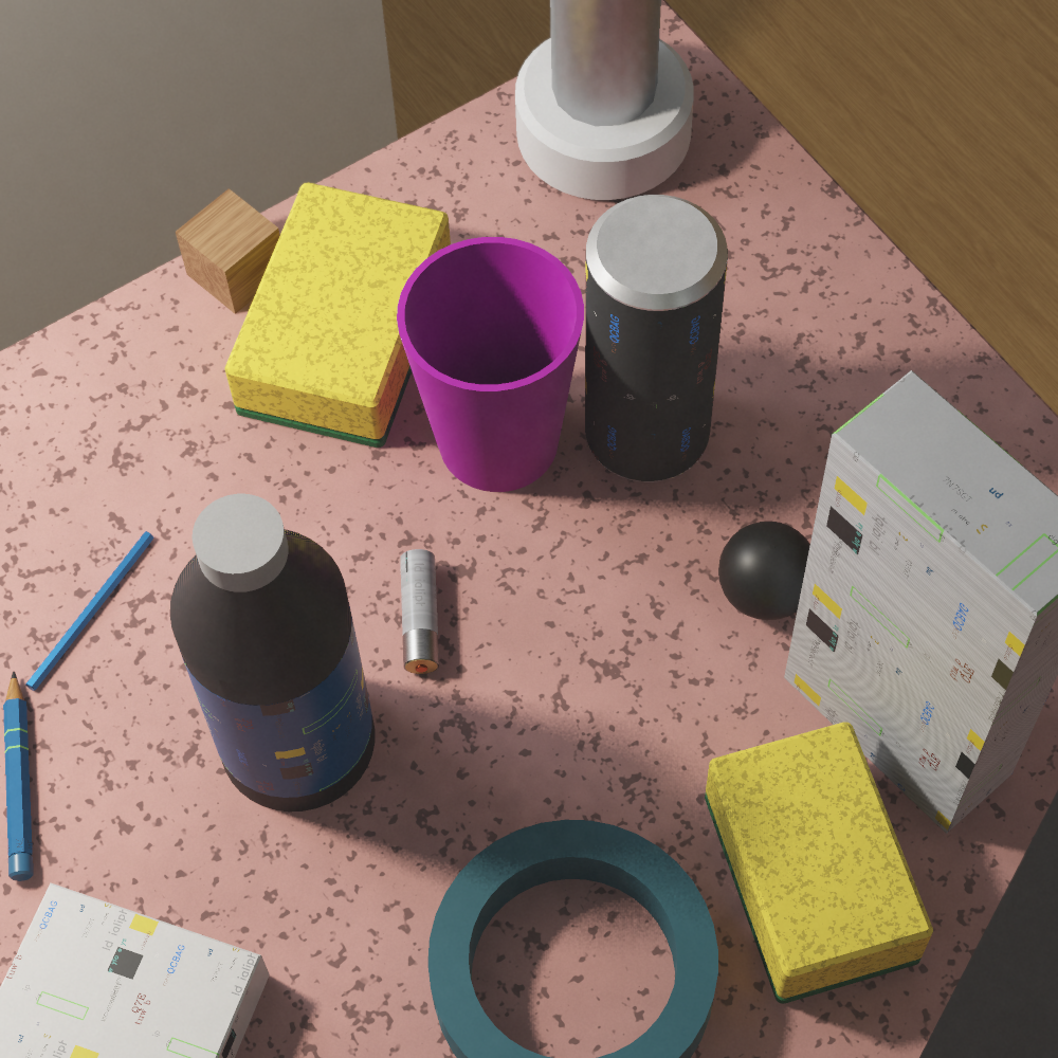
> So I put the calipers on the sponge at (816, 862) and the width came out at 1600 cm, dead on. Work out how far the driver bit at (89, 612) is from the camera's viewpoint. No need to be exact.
87 cm
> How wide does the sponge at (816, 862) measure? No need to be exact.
1600 cm can't be right. It looks like about 6 cm.
